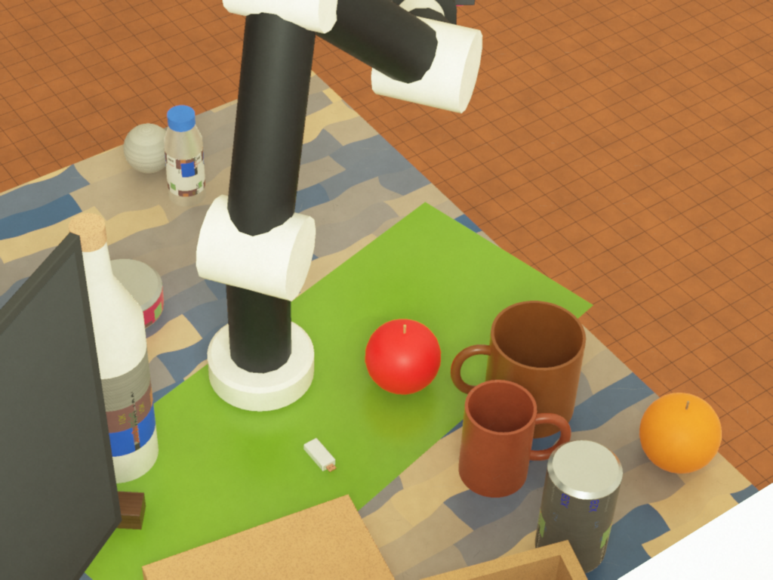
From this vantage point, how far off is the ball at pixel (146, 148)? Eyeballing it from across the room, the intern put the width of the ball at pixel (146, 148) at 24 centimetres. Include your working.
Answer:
Real span ≈ 4.7 cm
Edge pixels: (123, 148), (164, 148)
Span in the image = 164 - 123 = 41 px
Focal length ≈ 1570 px
Distance = focal length · real span / span in the image = 1570 · 4.7 / 41 = 180.0 cm
